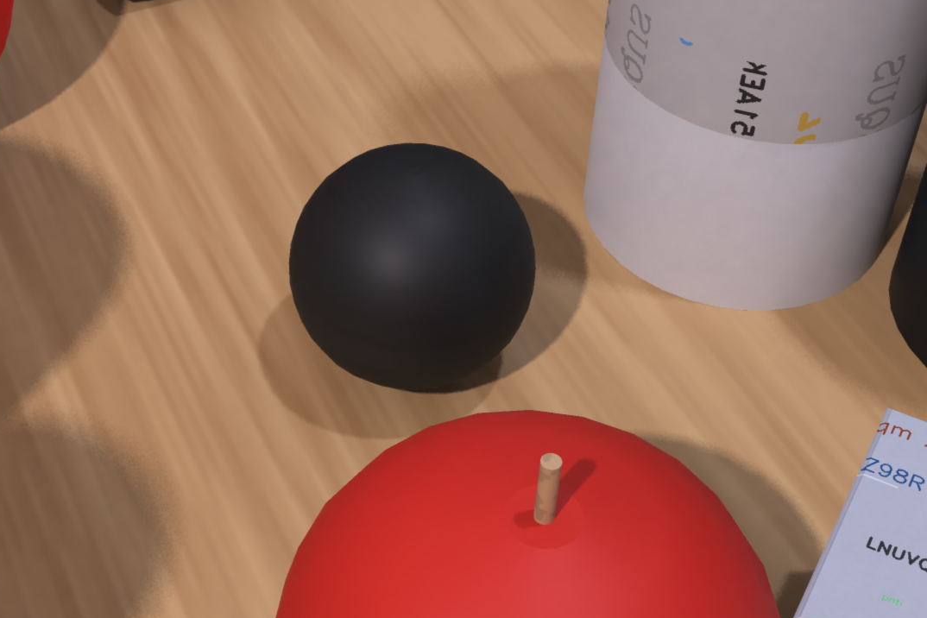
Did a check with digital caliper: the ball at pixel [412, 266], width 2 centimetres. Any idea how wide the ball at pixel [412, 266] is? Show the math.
Physical size ~ 2.0 cm (from the question)
There's nothing to calculate: the width is 2.0 cm.
